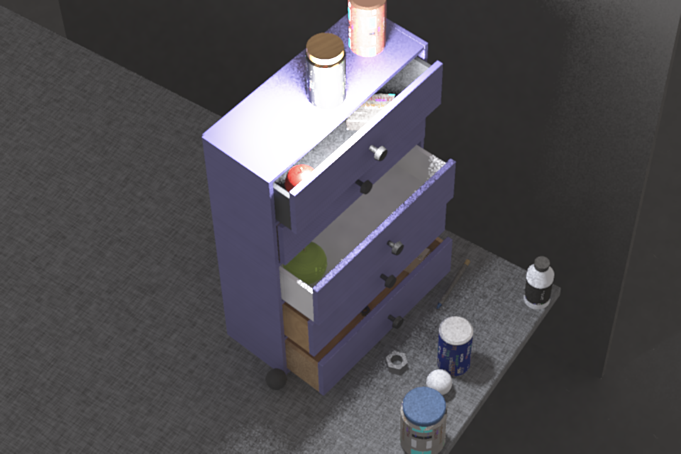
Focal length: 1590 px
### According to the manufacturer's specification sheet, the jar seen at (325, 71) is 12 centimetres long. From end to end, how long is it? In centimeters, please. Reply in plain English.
It's 12 centimetres long.

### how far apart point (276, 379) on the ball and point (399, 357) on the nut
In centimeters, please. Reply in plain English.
Straight line: 22 centimetres.

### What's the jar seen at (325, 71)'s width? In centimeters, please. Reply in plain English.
6 centimetres wide.

